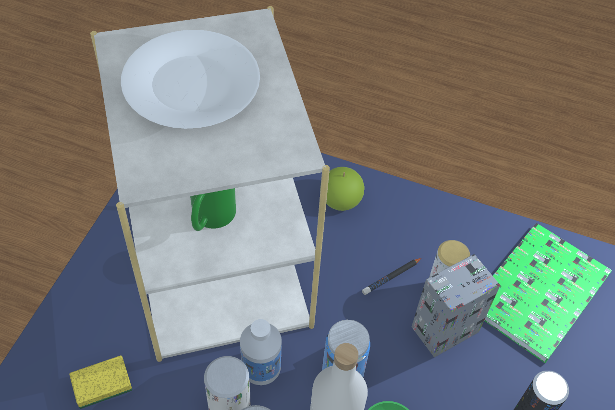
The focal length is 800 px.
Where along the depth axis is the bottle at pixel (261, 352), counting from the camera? Approx. 121.8 centimetres
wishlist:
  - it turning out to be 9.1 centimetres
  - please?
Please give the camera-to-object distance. Approx. 121.8 centimetres
